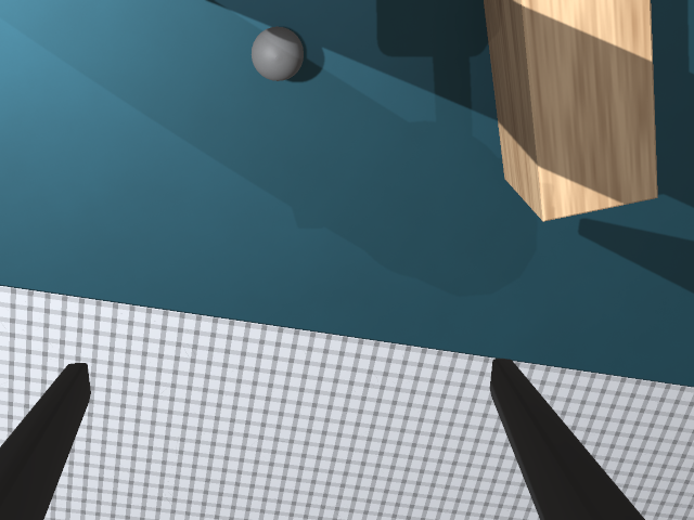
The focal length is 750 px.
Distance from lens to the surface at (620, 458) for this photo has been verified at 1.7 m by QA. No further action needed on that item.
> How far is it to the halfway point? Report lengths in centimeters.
85 cm.
